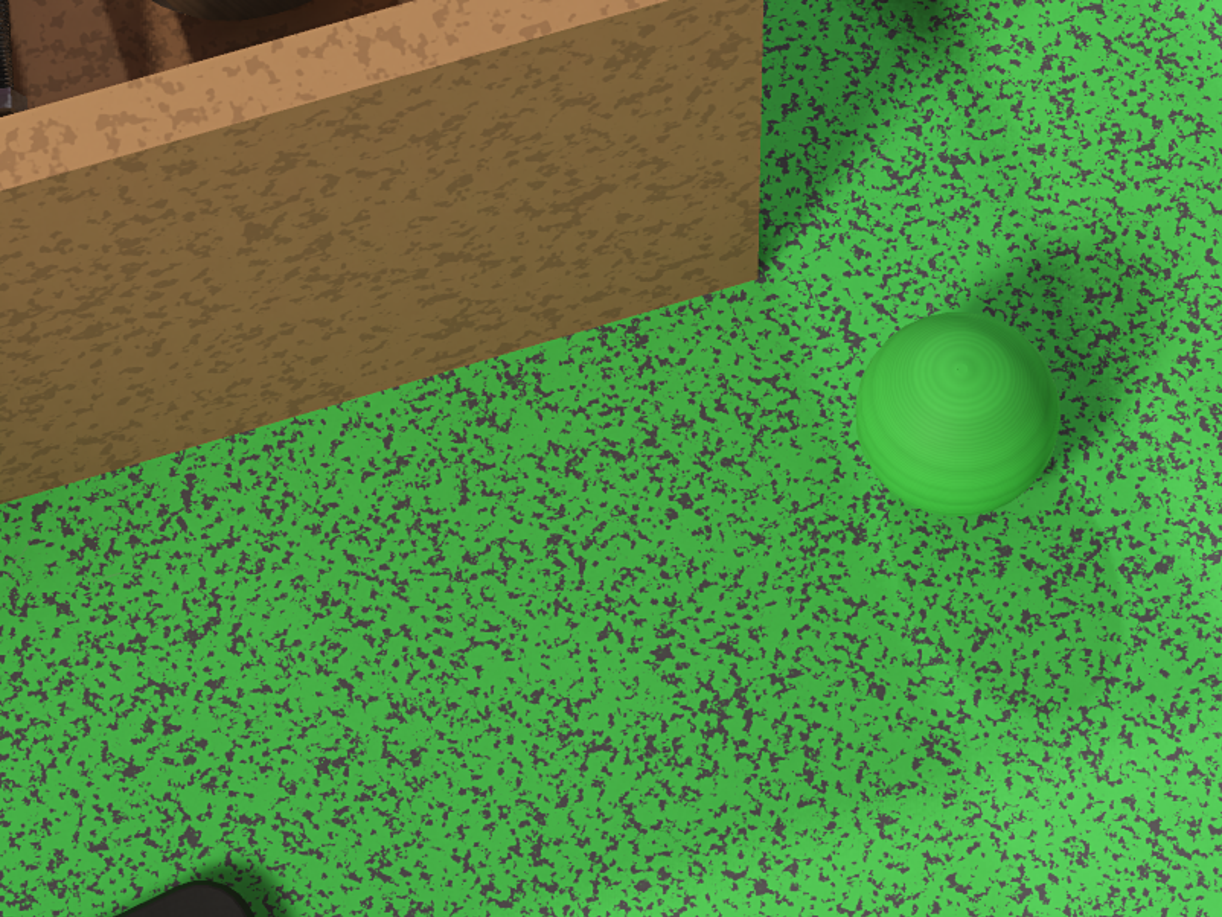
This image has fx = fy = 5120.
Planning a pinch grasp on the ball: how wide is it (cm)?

3.9

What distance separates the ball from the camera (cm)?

97.6

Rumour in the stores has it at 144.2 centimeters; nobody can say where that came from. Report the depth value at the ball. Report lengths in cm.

97.6

